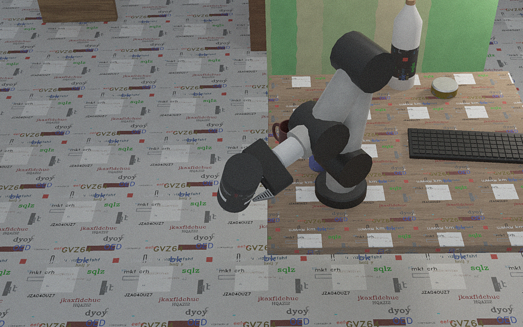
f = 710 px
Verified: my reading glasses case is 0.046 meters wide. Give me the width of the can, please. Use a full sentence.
The true width of the can is 0.08 meters.
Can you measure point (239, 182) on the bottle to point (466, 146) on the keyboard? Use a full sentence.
The segment joining point (239, 182) on the bottle and point (466, 146) on the keyboard has a length of 0.83 meters.
